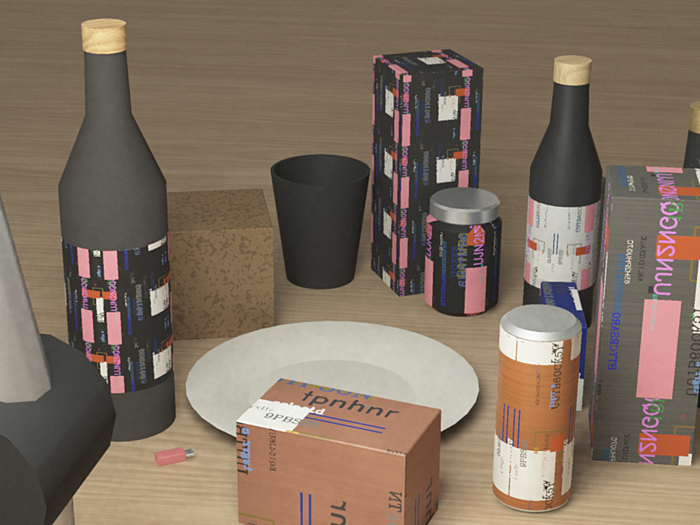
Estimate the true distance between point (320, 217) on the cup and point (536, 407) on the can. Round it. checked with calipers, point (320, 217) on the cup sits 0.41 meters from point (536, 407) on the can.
In the real scene, point (320, 217) on the cup and point (536, 407) on the can are separated by 0.41 meters, point to point.
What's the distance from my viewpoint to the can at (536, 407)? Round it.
Along the camera's viewing axis, the can at (536, 407) is 1 meter out.
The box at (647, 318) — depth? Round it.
The box at (647, 318) has a depth from the camera of 1.06 meters.
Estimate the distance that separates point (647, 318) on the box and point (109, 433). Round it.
A string stretched from point (647, 318) on the box to point (109, 433) would measure 0.42 meters.
